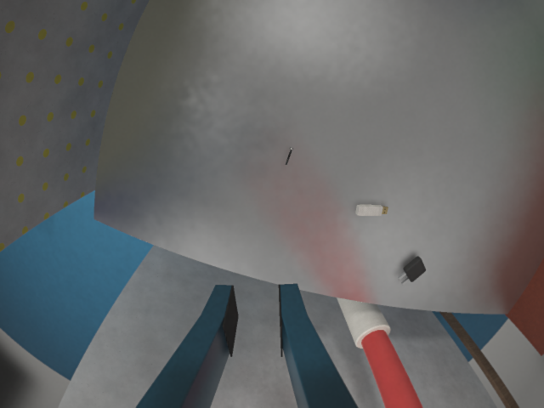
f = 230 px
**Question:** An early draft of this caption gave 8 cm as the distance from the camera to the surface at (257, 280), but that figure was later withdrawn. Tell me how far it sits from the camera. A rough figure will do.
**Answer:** Roughly 89 cm.

